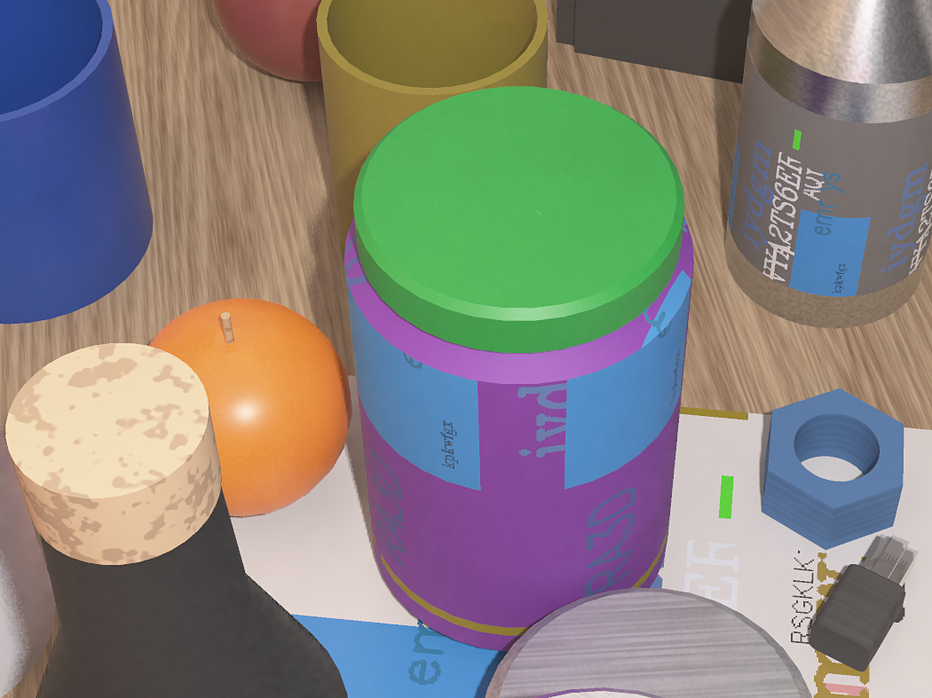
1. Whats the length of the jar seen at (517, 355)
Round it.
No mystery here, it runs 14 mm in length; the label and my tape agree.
It looks closer to 14 cm, so I'd double-check that 14 mm.
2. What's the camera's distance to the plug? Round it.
Approximately 54 cm.
